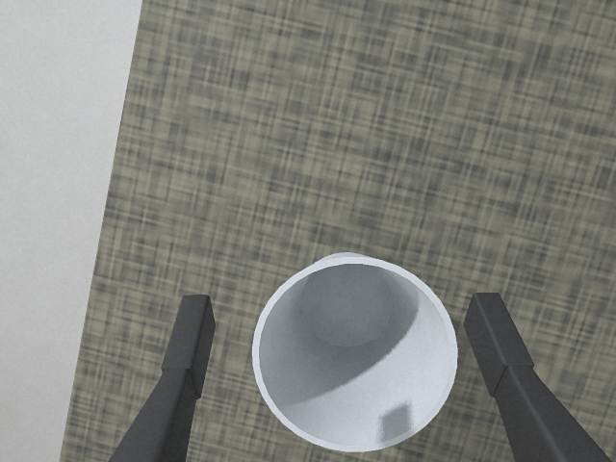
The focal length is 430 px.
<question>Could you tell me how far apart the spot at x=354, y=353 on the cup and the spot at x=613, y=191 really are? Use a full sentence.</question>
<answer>The spot at x=354, y=353 on the cup and the spot at x=613, y=191 are 182 millimeters apart.</answer>
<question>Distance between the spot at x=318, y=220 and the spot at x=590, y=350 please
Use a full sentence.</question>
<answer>The 3D distance between the spot at x=318, y=220 and the spot at x=590, y=350 comes to 188 millimeters.</answer>
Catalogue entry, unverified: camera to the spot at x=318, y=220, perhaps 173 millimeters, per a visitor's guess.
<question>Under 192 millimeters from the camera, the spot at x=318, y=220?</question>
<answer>No</answer>
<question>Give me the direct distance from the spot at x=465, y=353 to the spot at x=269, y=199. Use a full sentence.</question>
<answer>A straight line from the spot at x=465, y=353 to the spot at x=269, y=199 would be 158 millimeters long.</answer>
